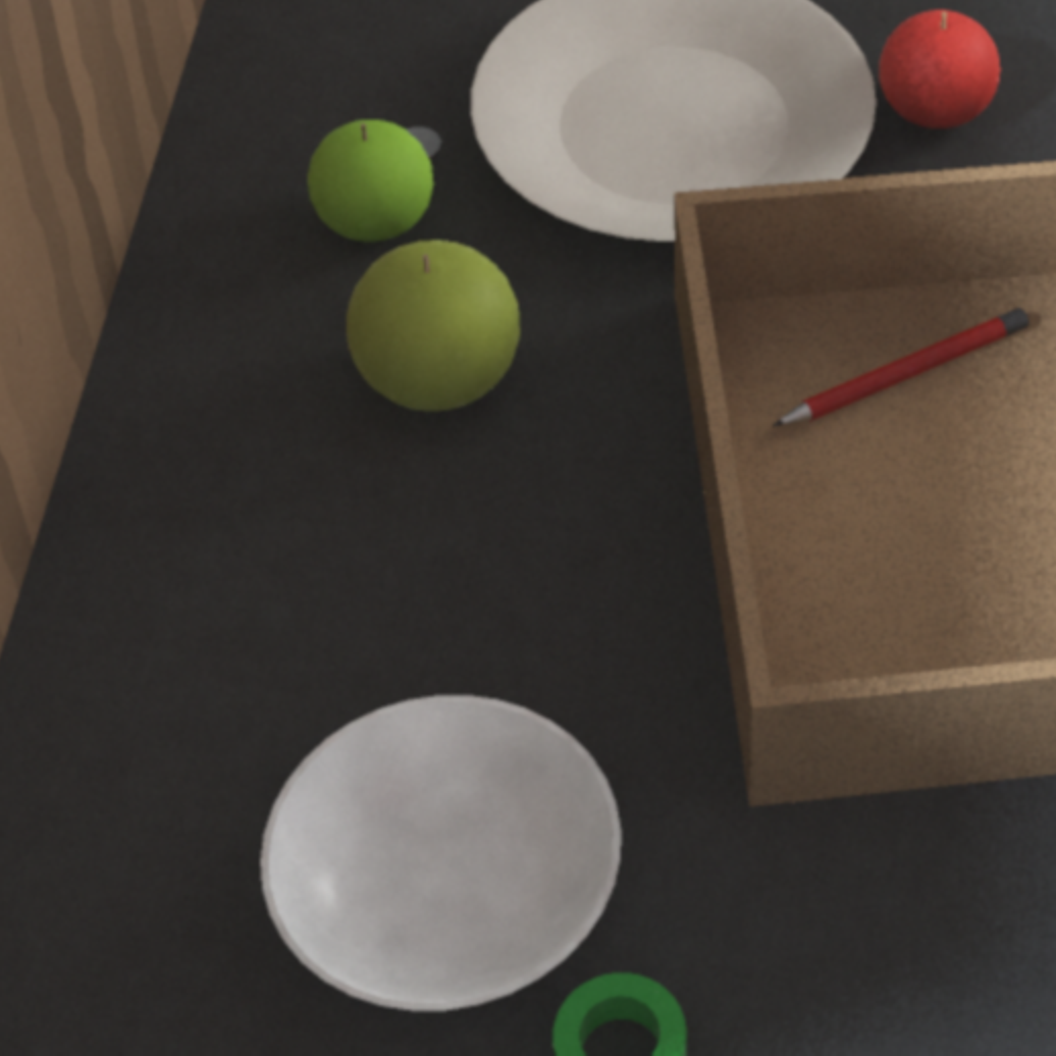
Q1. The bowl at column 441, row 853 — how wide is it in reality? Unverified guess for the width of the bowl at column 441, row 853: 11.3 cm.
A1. 14.5 cm.

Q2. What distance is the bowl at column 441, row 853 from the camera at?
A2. 109.1 cm.

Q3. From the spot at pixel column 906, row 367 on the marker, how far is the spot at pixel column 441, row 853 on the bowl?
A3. 33.6 cm.

